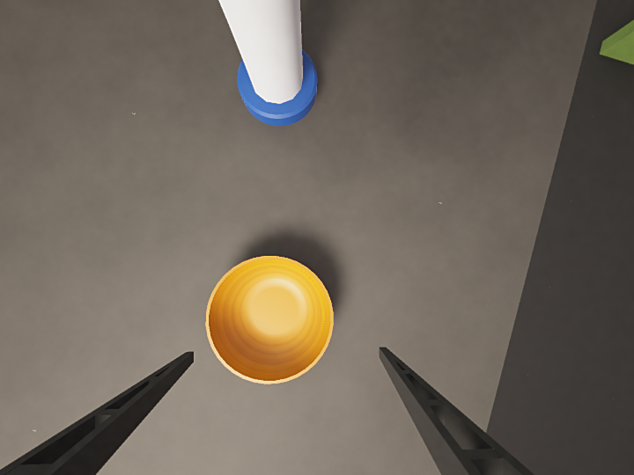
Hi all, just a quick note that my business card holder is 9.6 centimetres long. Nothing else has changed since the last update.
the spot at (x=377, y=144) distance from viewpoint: 29 centimetres.
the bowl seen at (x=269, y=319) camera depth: 28 centimetres.
